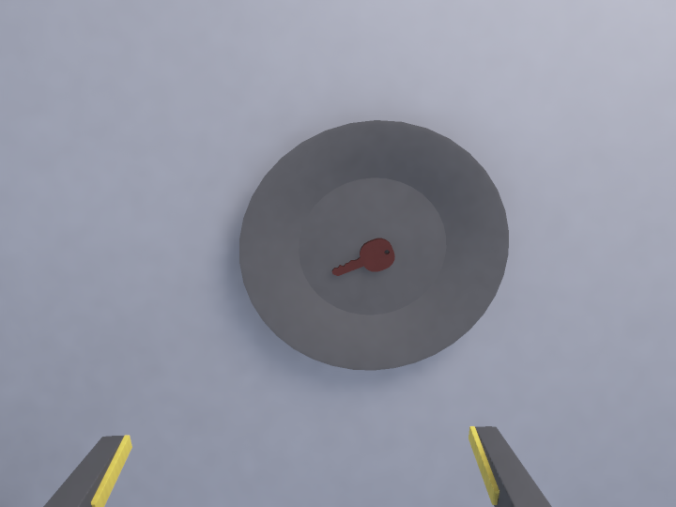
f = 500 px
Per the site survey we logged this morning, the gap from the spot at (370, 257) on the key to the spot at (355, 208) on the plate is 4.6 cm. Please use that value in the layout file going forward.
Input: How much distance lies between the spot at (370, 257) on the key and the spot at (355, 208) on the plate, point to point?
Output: 4.6 cm
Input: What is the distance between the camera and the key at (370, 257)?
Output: 43.8 cm
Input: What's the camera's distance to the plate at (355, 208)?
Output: 42.4 cm
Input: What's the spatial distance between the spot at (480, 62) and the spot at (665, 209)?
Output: 21.5 cm
